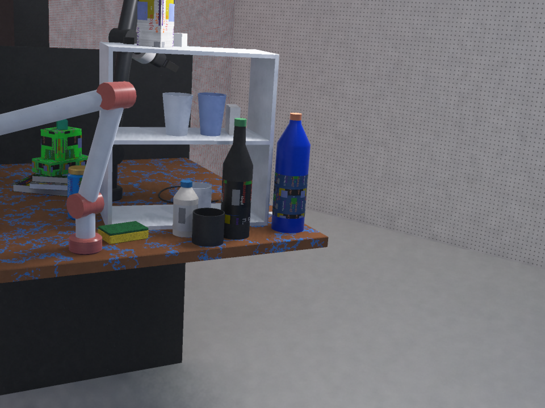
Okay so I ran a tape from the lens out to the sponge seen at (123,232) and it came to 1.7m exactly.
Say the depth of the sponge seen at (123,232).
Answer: 1.7m
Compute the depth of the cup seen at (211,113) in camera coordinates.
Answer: 1.85m
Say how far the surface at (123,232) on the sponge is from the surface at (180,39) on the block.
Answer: 0.54m
